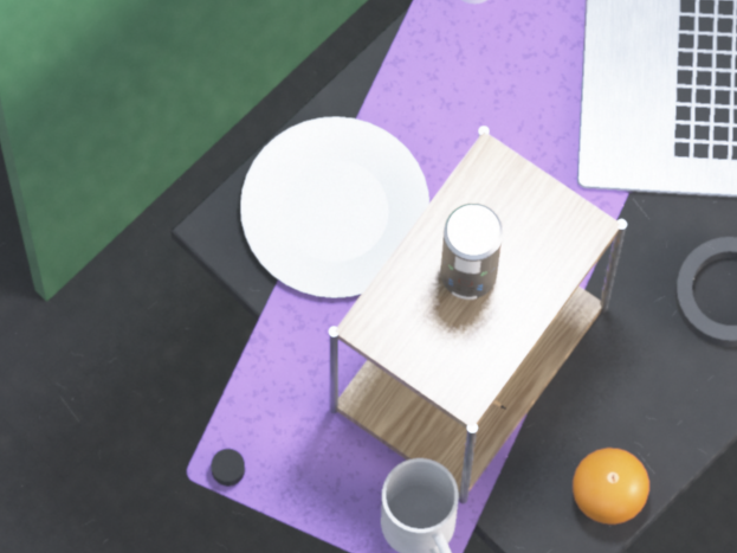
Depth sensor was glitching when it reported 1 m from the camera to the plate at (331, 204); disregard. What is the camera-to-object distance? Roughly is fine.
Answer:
4.2 m.
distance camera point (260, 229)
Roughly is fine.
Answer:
4.2 m.
